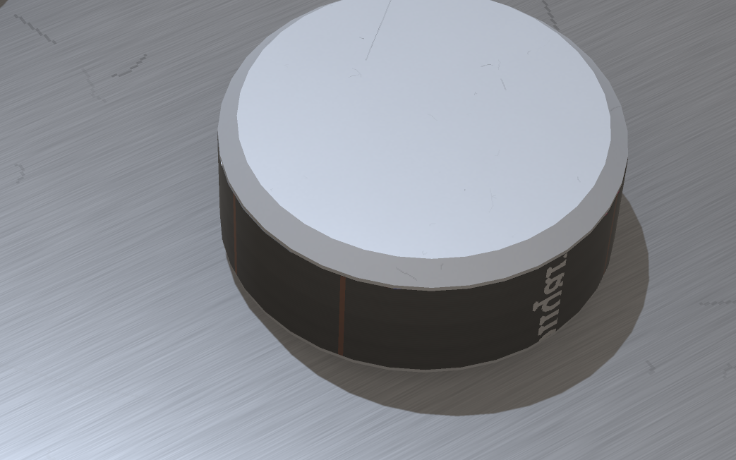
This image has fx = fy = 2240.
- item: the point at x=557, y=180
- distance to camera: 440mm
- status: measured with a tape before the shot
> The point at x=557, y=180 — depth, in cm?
44 cm
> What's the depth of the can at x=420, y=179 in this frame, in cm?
43.9 cm
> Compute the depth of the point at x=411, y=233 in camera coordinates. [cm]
43 cm
